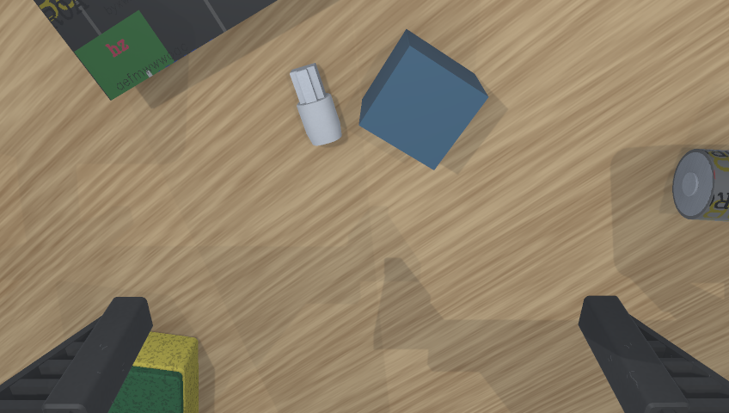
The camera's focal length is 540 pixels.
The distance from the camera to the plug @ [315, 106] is 24.2 cm.
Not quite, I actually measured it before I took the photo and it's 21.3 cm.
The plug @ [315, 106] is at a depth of 21.3 cm.
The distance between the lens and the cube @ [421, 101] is 18.9 cm.
